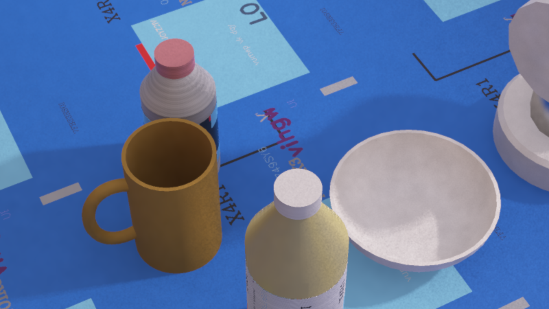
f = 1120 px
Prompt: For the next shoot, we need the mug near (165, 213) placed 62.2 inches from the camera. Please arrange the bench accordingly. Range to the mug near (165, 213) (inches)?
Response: 31.9 inches

